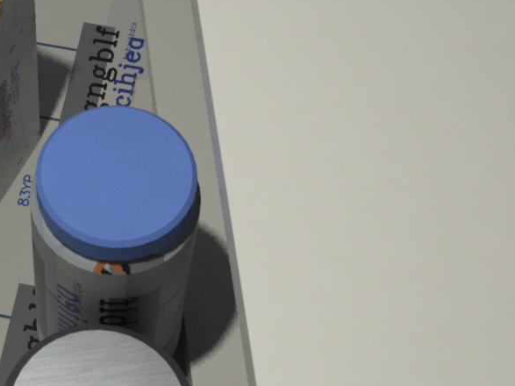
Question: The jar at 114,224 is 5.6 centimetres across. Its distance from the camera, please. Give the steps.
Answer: Real span: about 5.6 cm, as given
Opposite edges: (31, 217), (195, 236)
Span in the image = sqrt((195 - 31)^2 + (236 - 217)^2) = 165 px
Focal length: about 1450 px
Depth = focal length * real span / span in the image = 1450 * 5.6 / 165 = 49.2 cm
